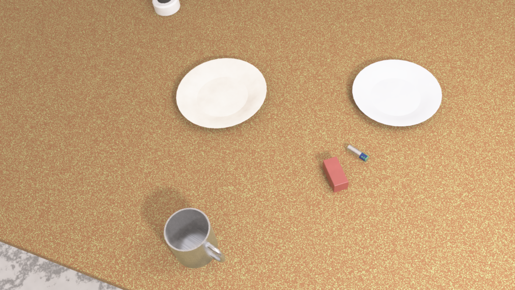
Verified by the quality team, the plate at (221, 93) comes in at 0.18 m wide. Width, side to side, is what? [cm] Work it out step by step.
True size ≈ 18.0 cm (given)
Answer: 18.0 cm
